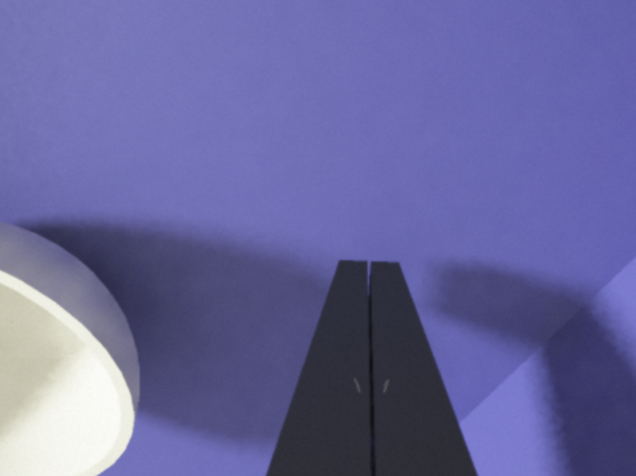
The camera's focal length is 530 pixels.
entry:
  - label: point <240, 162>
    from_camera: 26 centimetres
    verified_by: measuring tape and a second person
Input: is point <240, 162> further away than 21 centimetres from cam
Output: Yes.
